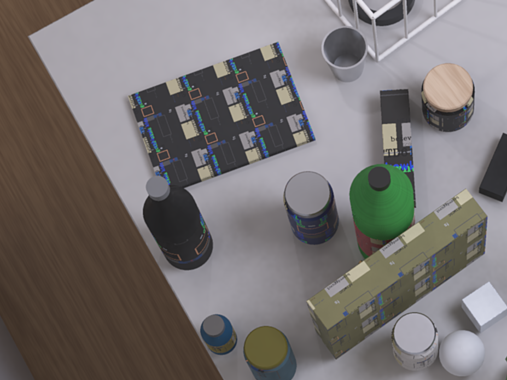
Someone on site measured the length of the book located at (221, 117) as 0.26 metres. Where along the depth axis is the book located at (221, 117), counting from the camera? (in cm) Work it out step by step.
Physical size = 26.0 cm, as given
Edges: (145, 145), (296, 91)
Apparent size = √((296 − 145)² + (145 − 91)²) = 160 px
Focal length ≈ 1800 px
Depth = focal length × physical size / apparent size = 1800 × 26.0 / 160 = 292.5 cm
